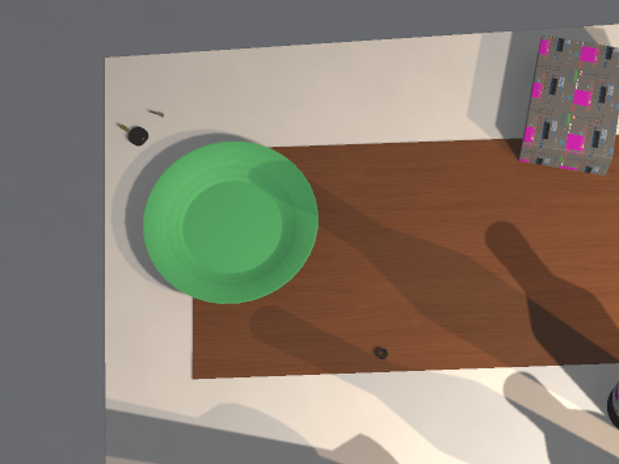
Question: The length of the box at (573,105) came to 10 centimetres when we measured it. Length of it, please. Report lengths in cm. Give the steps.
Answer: Physical size = 10.0 cm (your figure)
There's nothing to calculate: the length is 10.0 cm.
